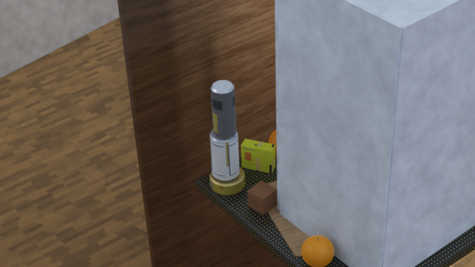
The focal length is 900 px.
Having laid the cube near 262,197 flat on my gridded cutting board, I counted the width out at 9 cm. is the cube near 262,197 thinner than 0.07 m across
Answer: no
